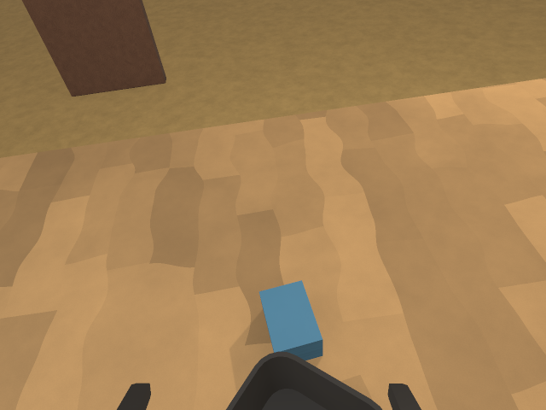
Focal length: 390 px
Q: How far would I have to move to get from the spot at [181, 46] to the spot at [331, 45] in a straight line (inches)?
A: 35.2 inches.
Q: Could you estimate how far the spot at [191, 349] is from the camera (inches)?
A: 12.6 inches.
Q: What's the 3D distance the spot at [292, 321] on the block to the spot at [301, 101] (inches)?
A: 61.5 inches.
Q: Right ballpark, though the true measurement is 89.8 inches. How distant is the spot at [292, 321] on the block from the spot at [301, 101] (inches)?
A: 89.8 inches.
